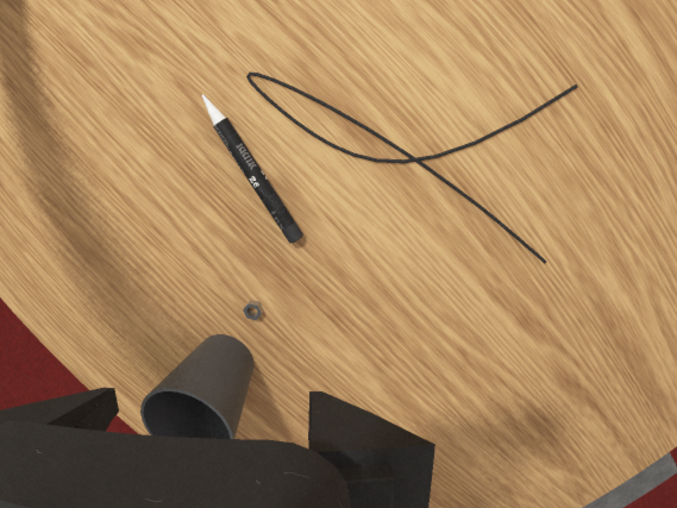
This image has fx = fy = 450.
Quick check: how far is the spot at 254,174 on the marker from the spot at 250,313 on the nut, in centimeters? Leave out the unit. 13.6
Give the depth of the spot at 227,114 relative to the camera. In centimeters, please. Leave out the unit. 35.3
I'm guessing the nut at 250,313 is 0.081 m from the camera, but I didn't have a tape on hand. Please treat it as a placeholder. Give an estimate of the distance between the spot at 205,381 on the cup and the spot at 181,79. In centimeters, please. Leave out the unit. 25.7
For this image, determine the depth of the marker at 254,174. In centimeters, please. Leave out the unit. 35.5
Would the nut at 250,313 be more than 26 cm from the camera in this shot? Yes.
